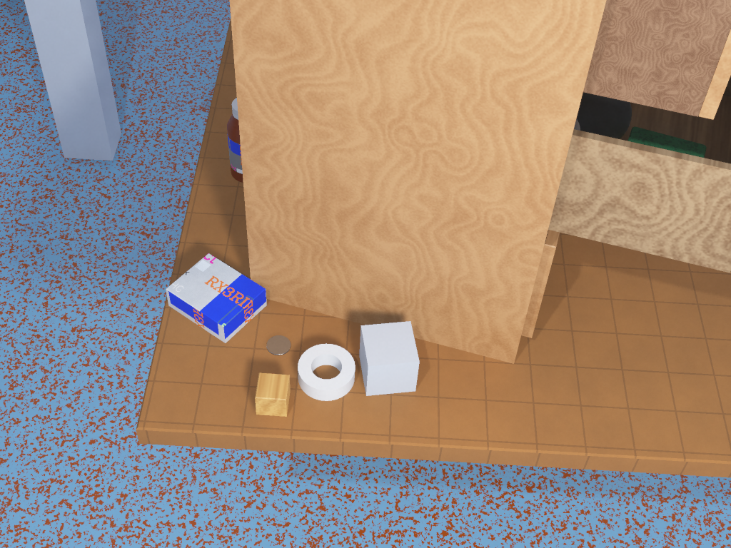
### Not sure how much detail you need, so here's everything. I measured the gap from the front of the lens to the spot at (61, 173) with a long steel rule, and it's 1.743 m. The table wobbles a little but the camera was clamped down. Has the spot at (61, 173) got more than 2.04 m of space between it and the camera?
no

